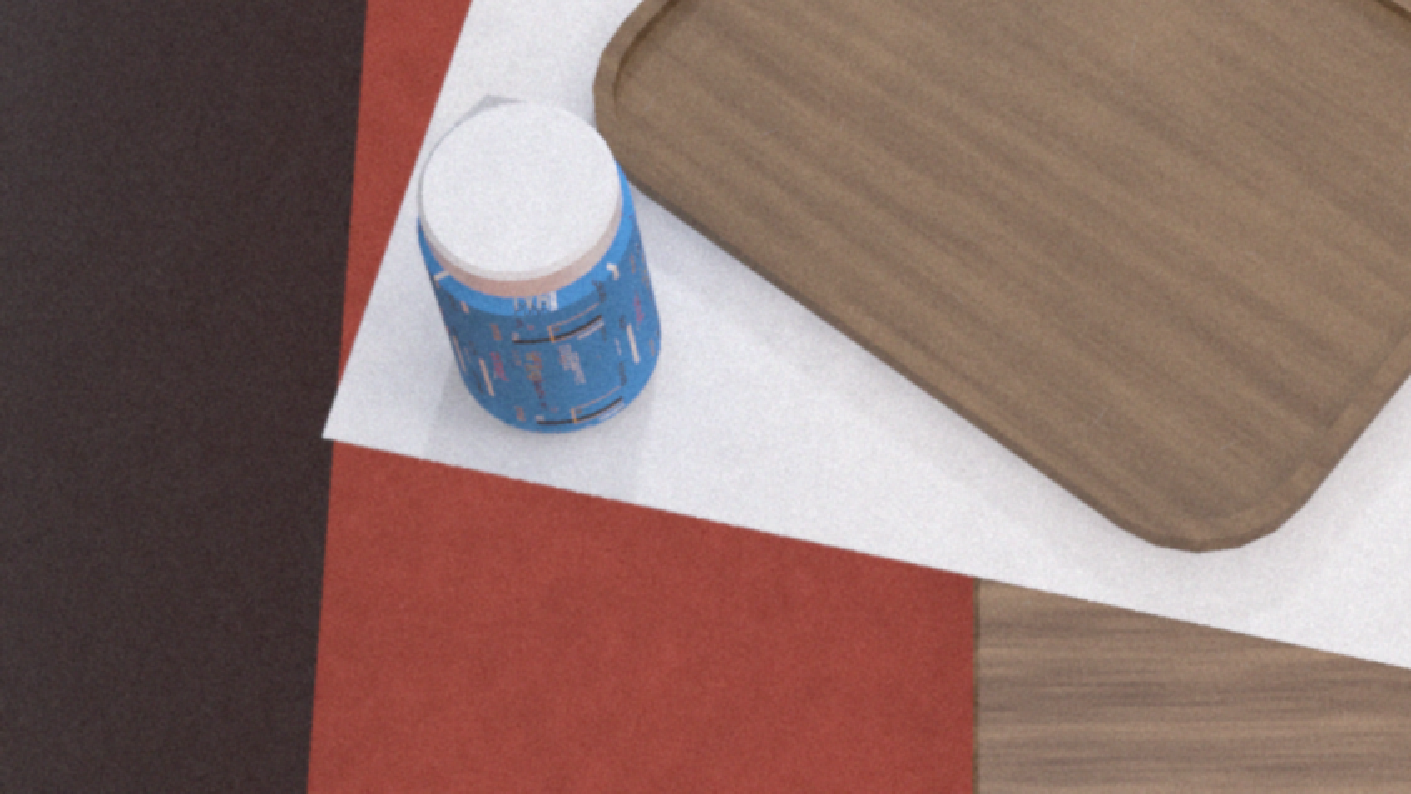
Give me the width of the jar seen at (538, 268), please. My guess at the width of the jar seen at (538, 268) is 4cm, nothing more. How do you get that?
Depth ≈ 136.3 cm
Opposite edges: (436, 298), (639, 237)
Size in the image = √((639 − 436)² + (298 − 237)²) = 212 px
Focal length ≈ 4550 px
Real size = depth × size in the image / focal length = 136.3 × 212 / 4550 = 6.4 cm
